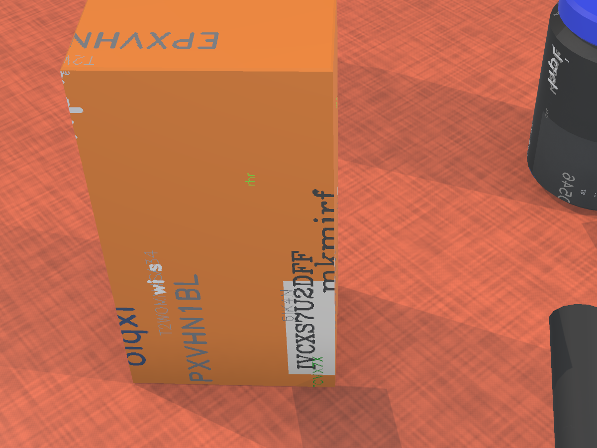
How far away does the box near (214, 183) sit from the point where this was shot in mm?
367 millimetres.
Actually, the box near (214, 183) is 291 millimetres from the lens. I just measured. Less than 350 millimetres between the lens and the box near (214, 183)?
yep
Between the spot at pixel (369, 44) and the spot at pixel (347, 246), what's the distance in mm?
148 millimetres
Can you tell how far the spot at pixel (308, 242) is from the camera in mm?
It's 306 millimetres away.
